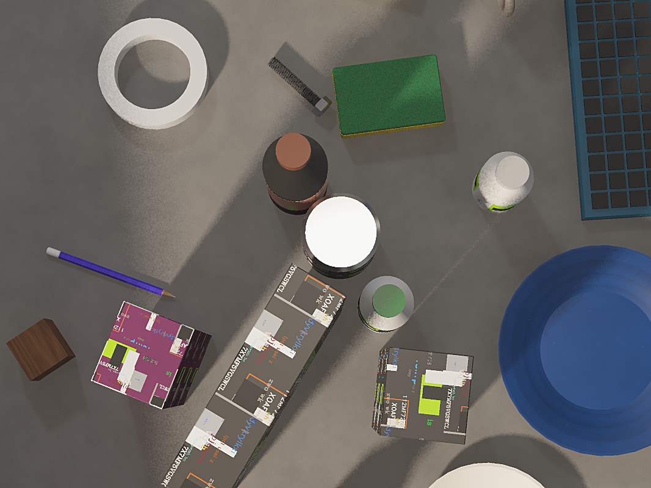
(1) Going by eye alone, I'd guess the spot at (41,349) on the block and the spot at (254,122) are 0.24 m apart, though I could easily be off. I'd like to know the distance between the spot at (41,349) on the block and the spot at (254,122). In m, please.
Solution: 0.31 m.
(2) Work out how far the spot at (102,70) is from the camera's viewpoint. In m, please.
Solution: 1.47 m.
